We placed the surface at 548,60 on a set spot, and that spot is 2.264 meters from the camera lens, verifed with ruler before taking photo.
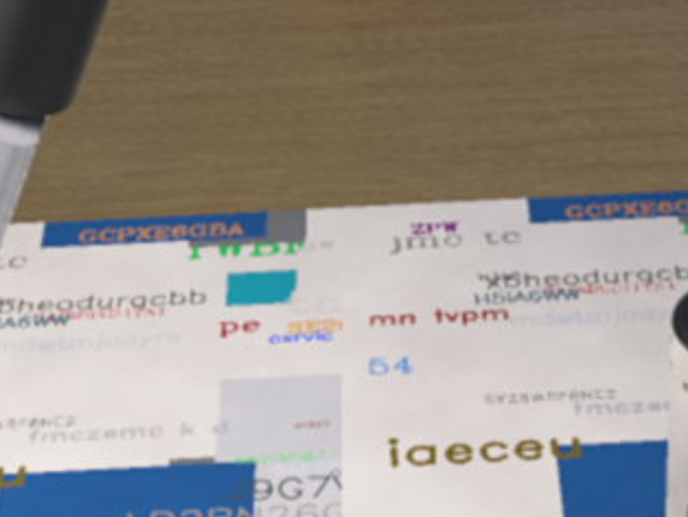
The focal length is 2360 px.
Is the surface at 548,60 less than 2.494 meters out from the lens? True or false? true
